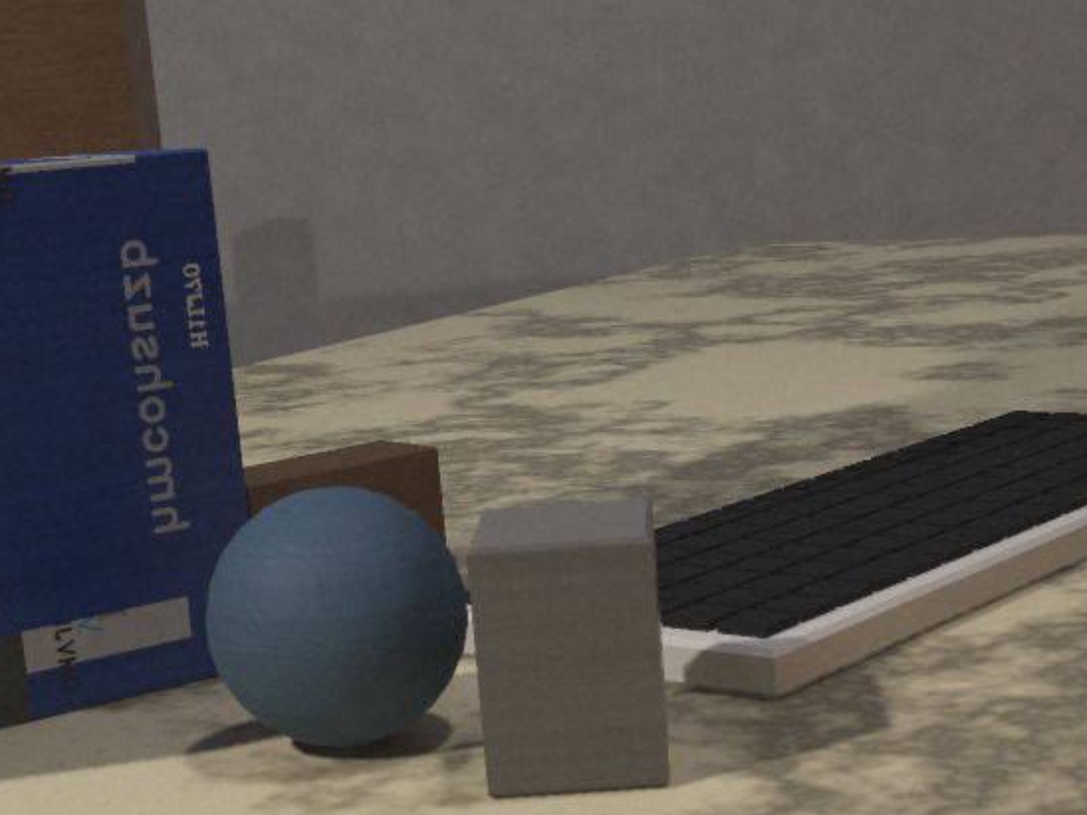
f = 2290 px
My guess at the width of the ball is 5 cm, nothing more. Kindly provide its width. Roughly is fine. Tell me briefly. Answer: Just about 6 cm.
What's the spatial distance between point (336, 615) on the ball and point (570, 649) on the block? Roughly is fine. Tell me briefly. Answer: Looks like 6 cm.
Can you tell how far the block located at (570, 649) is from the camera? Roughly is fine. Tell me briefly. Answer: Estimated at 53 cm.
